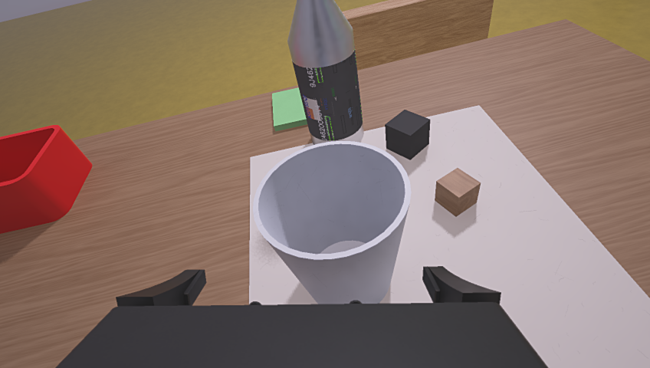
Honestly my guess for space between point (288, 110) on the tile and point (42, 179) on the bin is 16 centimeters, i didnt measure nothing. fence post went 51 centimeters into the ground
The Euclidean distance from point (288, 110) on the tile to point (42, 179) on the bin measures 25.8 centimeters.
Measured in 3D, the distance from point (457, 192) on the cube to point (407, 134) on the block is 7.4 centimeters.
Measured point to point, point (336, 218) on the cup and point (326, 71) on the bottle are 12.6 centimeters apart.
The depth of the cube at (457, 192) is 26.5 centimeters.
